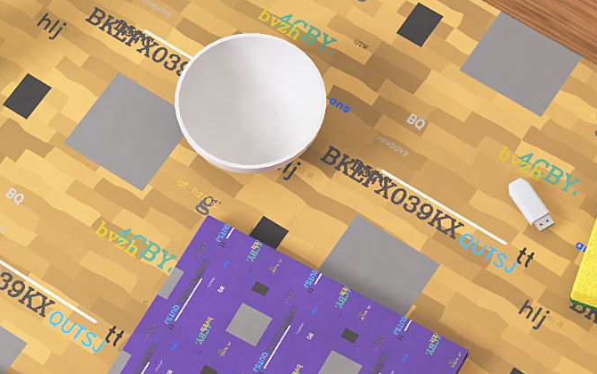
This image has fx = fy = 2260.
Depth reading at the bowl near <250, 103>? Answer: Approximately 6.1 ft
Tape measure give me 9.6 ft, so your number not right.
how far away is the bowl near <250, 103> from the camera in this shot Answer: 9.6 ft
